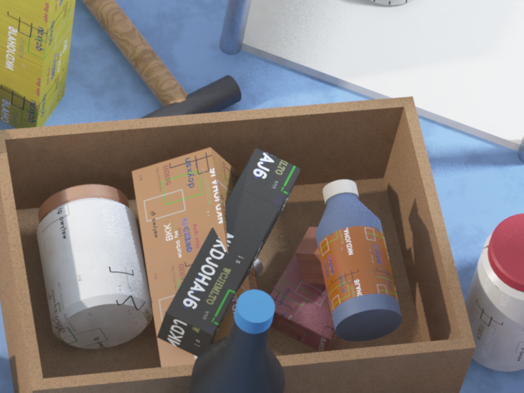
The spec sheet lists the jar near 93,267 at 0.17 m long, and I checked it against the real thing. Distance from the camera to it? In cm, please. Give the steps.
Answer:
Physical size ≈ 17.0 cm (your figure)
Endpoints: (80, 185), (107, 347)
Size in pixels = √((107 - 80)² + (347 - 185)²) = 164 px
Focal length ≈ 3000 px
Depth = focal length · physical size / size in pixels = 3000 · 17.0 / 164 = 311.0 cm
